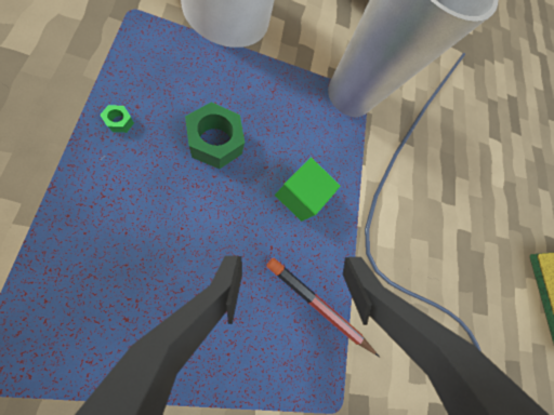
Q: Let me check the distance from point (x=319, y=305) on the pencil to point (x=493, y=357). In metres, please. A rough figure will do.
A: 0.18
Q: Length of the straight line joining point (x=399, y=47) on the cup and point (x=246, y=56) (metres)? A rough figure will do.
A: 0.13
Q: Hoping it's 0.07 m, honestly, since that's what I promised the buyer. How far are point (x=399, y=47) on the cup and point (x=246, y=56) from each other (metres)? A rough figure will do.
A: 0.13
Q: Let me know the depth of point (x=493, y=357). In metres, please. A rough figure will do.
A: 0.21
